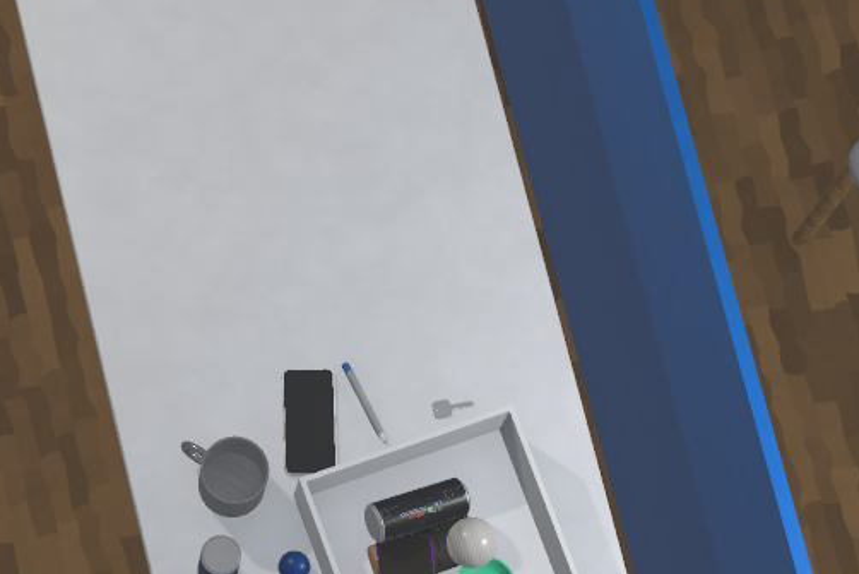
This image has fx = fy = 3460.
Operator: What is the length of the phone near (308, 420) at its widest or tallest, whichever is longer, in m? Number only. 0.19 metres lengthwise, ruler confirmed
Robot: 0.19
